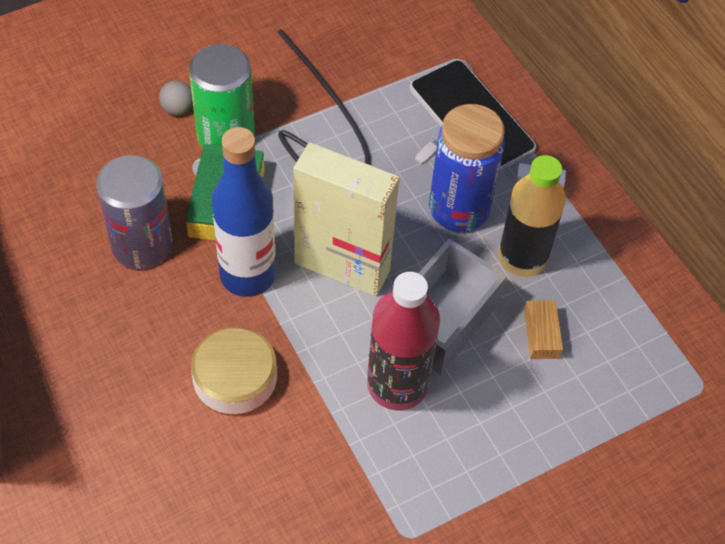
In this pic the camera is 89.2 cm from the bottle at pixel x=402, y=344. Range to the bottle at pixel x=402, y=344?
89.2 cm
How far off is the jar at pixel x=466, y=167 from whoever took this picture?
98.6 cm
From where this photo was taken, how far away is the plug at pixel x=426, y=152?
110.3 cm
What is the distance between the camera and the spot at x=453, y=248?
101.2 cm
